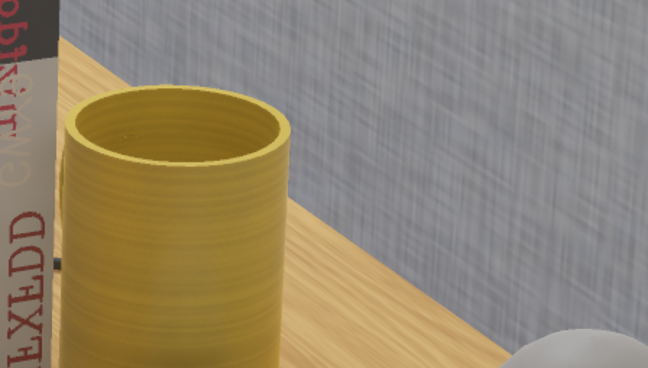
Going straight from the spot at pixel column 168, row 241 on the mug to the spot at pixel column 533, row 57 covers 516 mm.
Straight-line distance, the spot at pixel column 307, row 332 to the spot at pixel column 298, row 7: 558 mm.
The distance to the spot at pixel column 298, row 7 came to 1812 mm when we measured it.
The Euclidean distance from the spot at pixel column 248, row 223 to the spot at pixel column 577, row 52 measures 466 mm.
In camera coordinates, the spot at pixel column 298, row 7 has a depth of 1812 mm.
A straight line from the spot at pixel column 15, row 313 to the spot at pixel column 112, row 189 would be 58 mm long.
